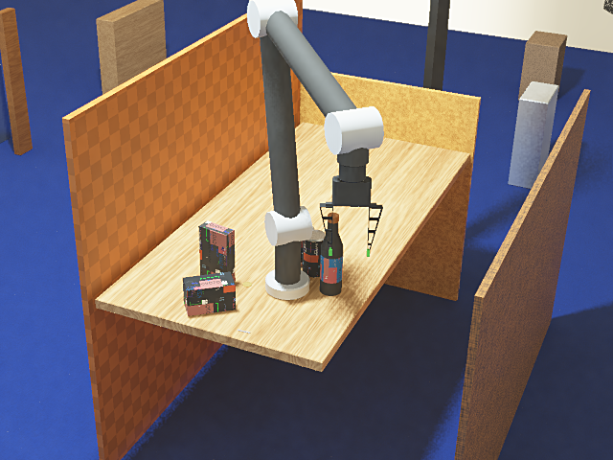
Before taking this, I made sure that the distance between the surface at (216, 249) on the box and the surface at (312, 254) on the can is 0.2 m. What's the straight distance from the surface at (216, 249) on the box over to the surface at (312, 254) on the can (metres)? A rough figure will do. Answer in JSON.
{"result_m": 0.2}

